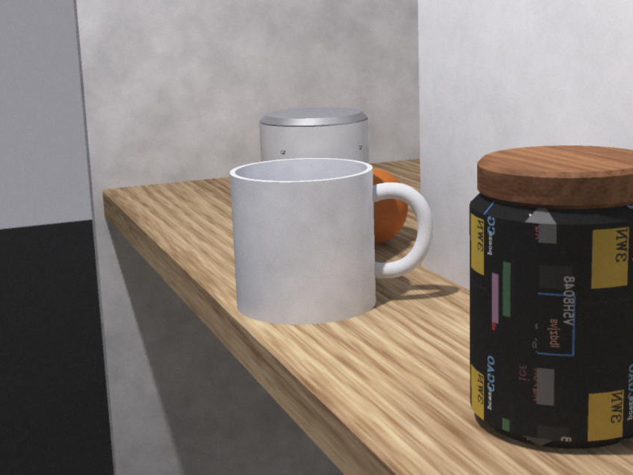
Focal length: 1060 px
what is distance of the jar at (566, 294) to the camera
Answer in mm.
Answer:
Estimated at 422 mm.
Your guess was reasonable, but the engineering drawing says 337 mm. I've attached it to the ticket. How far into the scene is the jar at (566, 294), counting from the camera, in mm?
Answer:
337 mm from the camera.
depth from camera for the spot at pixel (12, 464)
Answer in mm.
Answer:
1905 mm.
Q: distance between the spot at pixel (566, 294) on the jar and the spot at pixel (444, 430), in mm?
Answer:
I get 70 mm.
